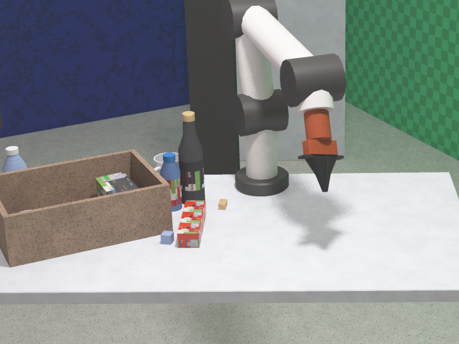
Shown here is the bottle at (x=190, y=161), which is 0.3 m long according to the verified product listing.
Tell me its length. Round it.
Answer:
0.3 m.
